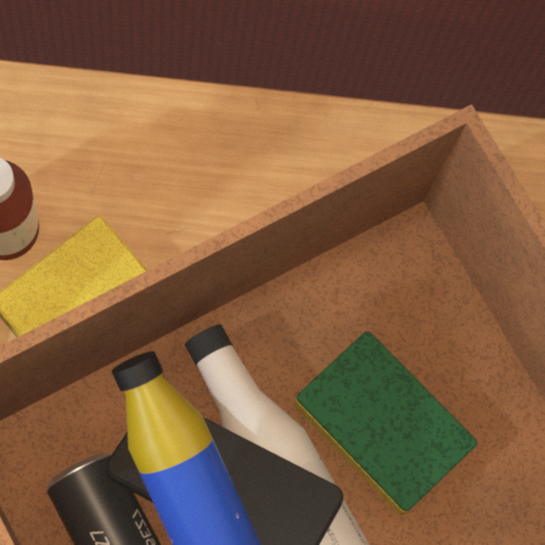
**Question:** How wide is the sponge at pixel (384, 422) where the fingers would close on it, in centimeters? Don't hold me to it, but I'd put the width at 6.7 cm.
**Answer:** Around 7.6 cm

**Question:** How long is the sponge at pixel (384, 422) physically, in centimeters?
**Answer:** Around 11 cm

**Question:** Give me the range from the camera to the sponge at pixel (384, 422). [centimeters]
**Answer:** Around 114.5 cm

